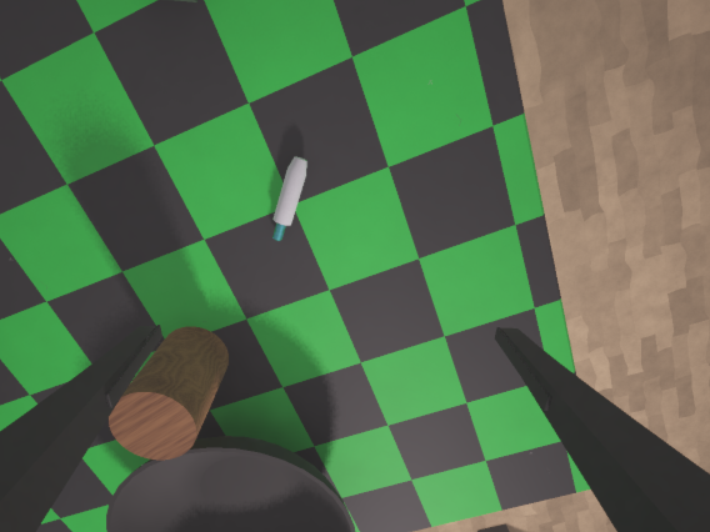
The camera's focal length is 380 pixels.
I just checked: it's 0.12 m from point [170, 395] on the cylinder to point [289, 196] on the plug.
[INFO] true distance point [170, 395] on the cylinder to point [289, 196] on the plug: 0.12 m
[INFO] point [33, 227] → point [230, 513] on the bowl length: 0.258 m
